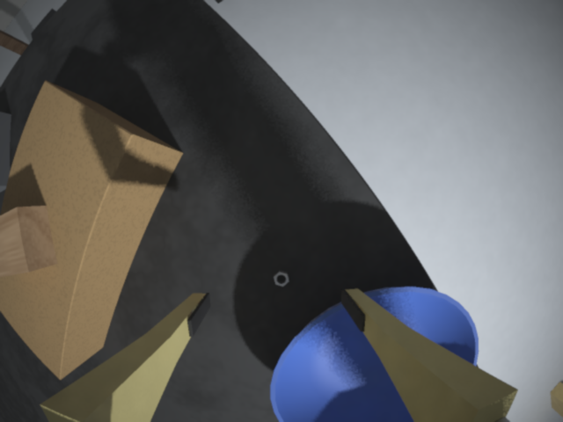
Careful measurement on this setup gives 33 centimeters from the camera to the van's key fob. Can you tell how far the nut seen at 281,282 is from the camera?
Approximately 18.9 centimeters.
